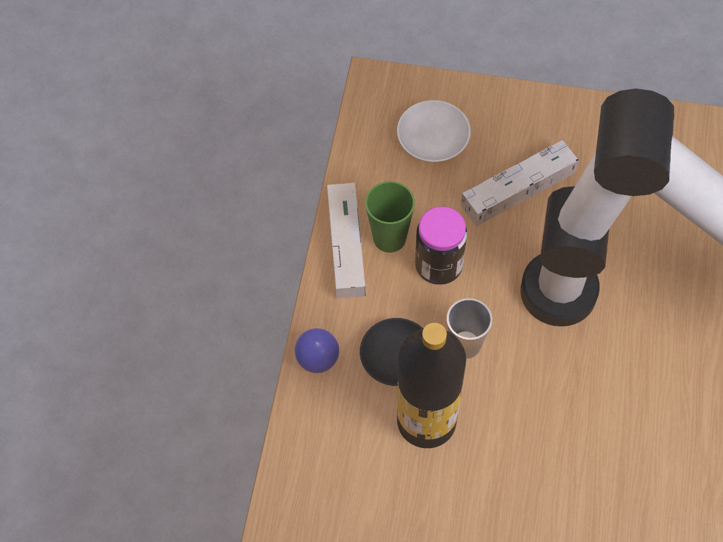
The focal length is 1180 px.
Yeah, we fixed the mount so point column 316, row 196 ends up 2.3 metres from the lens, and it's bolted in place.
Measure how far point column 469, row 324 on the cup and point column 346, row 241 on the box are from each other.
0.2 metres

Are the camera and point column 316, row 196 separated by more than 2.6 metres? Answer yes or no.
no

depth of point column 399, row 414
1.4 metres

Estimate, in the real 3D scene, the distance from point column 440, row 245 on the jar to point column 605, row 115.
0.3 metres

